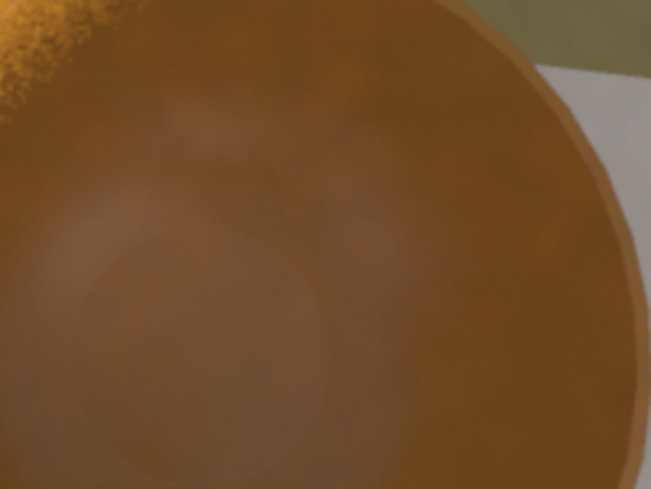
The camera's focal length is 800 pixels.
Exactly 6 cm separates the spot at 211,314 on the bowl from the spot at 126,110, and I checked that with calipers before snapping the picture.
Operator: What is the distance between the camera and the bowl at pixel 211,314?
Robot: 22.1 cm
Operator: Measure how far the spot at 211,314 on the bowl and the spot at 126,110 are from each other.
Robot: 6 cm
